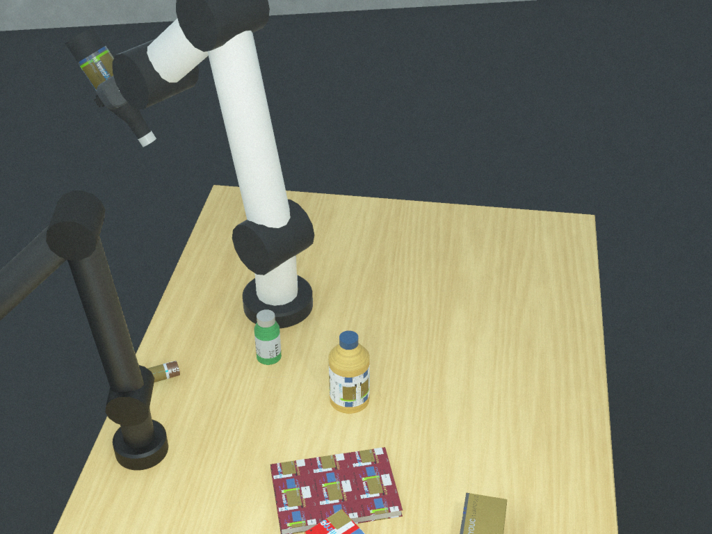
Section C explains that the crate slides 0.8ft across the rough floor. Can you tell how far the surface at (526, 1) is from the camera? roughly 14.1ft
